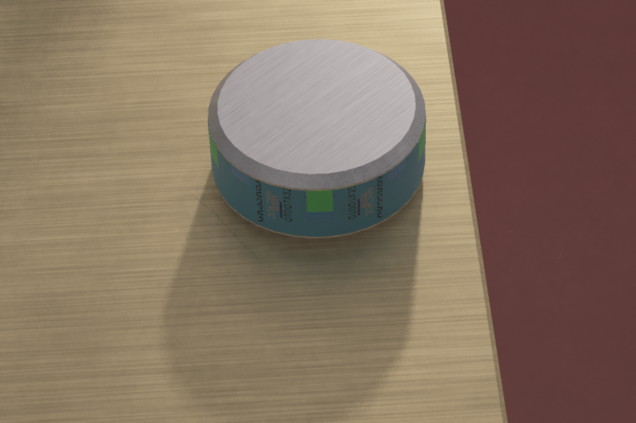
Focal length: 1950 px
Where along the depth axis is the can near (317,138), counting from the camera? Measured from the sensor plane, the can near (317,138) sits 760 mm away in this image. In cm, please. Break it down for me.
Distance = 76.0 cm (from the question)
No estimate is needed, so the answer is 76.0 cm.
